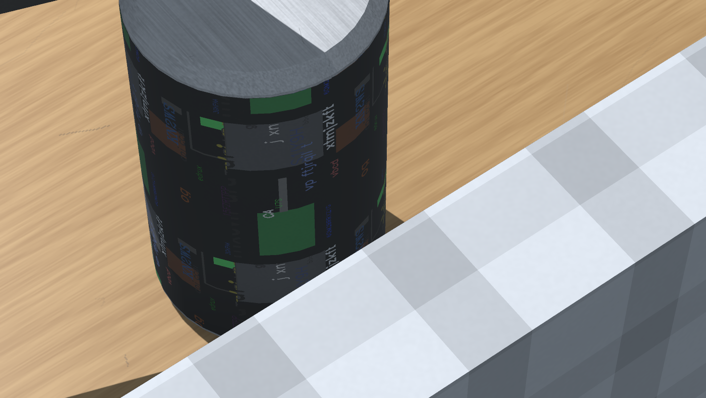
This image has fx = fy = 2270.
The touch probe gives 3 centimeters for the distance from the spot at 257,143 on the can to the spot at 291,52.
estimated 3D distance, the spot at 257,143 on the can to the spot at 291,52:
3 centimeters
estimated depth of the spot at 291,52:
61 centimeters
